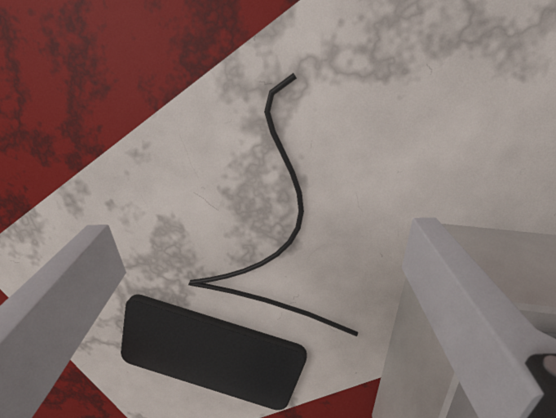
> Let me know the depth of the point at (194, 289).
0.252 metres
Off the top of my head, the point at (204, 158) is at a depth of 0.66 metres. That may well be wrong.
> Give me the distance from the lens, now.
0.213 metres
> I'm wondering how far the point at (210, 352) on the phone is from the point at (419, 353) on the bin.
0.167 metres
